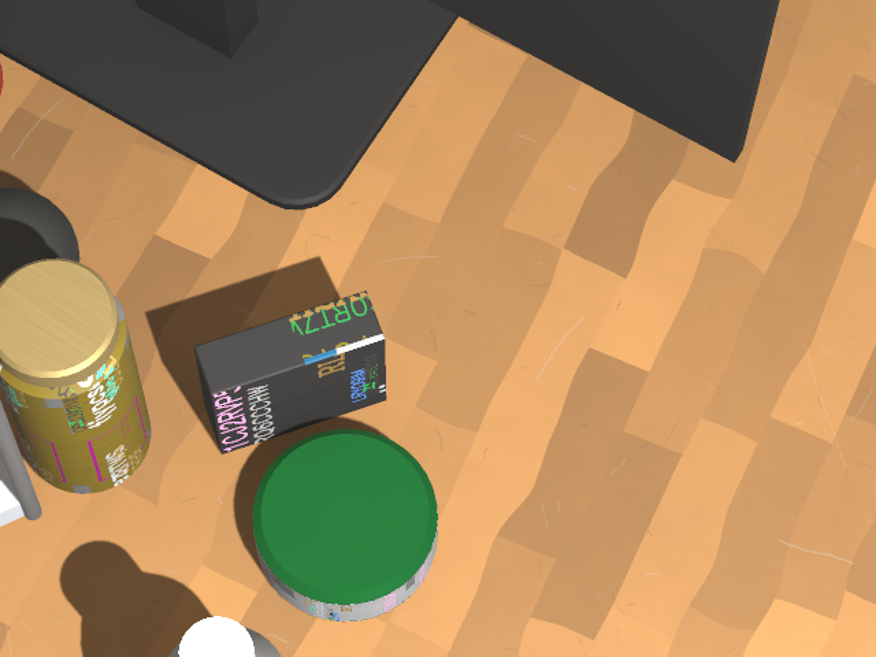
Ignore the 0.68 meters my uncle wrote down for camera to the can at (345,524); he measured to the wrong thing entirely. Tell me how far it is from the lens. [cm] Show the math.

True span ~ 8.4 cm
Edge pixels: (253, 524), (437, 524)
Apparent span = 437 - 253 = 184 px
Focal length ~ 2760 px
Depth = focal length * true span / apparent span = 2760 * 8.4 / 184 = 126.0 cm
